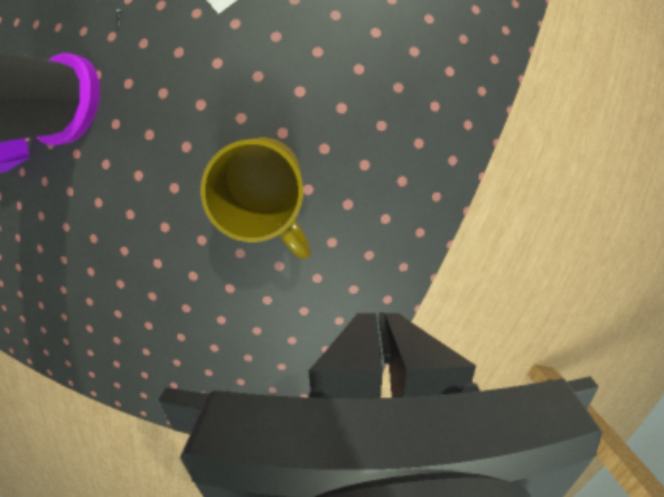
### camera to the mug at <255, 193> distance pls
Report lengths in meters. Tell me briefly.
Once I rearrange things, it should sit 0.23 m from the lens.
The camera is separated from the mug at <255, 193> by 0.289 m.

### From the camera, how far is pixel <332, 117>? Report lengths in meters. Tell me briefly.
The depth of pixel <332, 117> is 0.278 m.

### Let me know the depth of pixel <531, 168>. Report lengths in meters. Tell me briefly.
Seen from the camera, pixel <531, 168> lies at a depth of 1.008 m.

